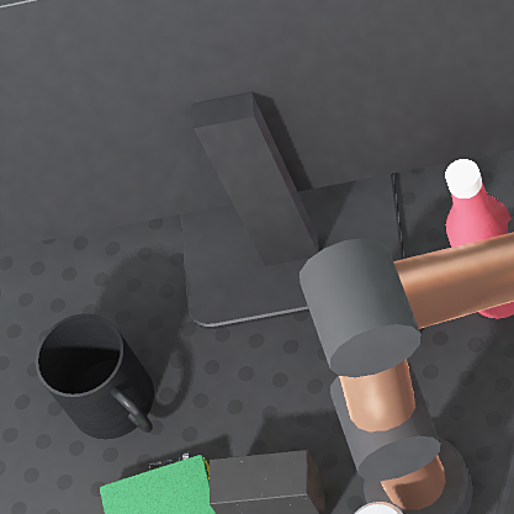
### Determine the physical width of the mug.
0.08 metres

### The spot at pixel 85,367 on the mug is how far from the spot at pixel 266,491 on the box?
0.27 metres

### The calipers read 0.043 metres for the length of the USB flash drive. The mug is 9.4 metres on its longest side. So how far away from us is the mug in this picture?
2.14 metres

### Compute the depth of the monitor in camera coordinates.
1.95 metres

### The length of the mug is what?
9.4 metres can't be right. It looks like about 0.13 metres.

